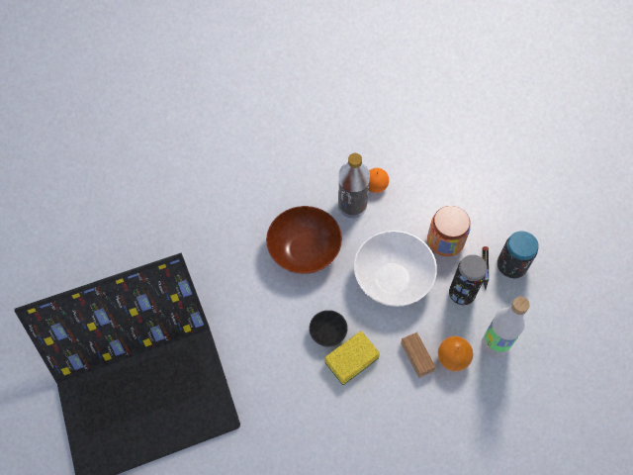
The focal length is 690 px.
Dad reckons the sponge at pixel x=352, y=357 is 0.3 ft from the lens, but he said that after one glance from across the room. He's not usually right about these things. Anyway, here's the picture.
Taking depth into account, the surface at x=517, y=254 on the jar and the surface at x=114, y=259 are 3 ft apart.
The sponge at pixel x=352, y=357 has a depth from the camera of 4.7 ft.
